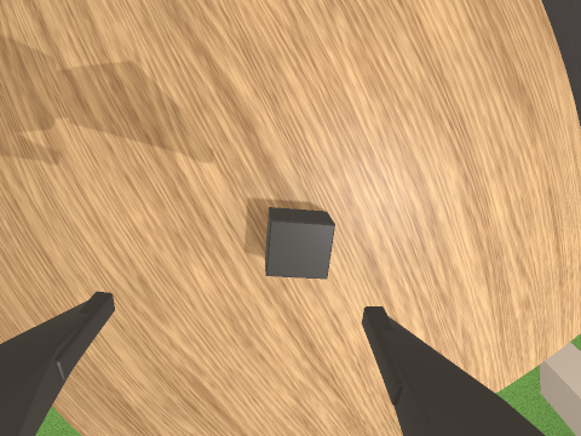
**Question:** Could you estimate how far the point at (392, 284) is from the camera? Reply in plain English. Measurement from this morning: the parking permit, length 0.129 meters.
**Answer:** It's about 0.263 meters away.

